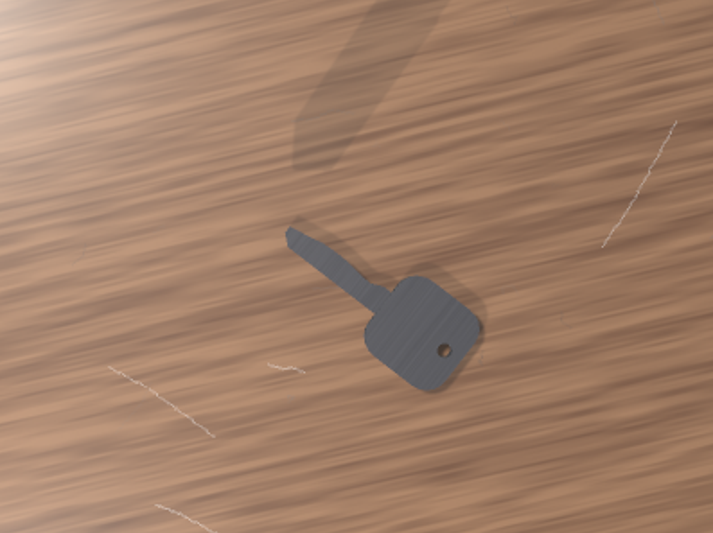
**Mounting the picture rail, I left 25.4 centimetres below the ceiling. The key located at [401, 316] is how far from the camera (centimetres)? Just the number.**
20.3

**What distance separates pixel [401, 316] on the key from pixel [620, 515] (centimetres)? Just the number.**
8.1

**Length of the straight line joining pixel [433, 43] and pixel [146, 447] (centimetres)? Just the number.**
13.6

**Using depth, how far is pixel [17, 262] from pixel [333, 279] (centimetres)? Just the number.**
8.7

